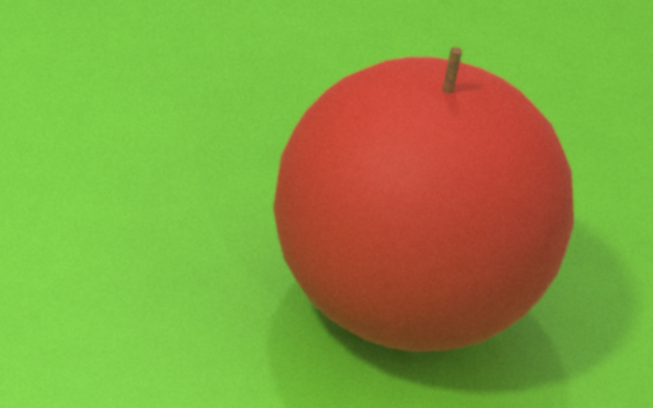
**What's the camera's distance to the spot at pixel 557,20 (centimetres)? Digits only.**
55

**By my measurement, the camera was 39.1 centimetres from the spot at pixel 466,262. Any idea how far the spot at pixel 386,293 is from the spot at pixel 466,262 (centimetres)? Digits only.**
1.8

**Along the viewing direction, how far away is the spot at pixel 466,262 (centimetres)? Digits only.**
39.1

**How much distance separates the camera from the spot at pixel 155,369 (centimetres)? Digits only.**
41.2

